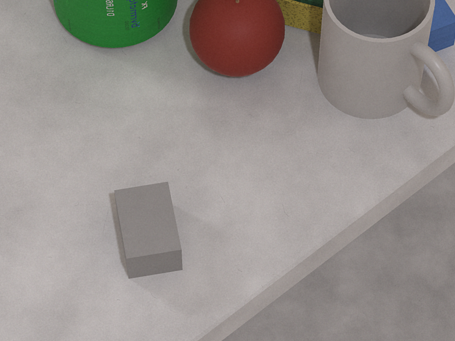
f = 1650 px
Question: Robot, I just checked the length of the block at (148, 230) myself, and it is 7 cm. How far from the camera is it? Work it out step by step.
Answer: Real size = 7.0 cm (from the question)
Edges: (141, 185), (156, 273)
Apparent size = √((156 - 141)² + (273 - 185)²) = 89 px
Depth = focal length × real size / apparent size = 1650 × 7.0 / 89 = 129.8 cm
